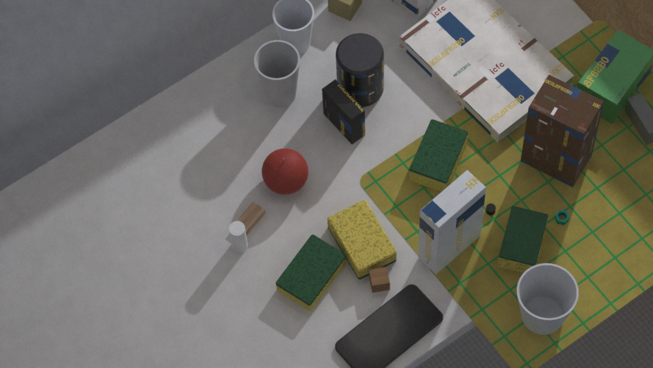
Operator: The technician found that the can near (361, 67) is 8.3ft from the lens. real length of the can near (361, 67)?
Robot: Approximately 0.4ft
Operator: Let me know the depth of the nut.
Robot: Approximately 8.3ft
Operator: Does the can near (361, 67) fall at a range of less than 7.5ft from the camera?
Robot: No
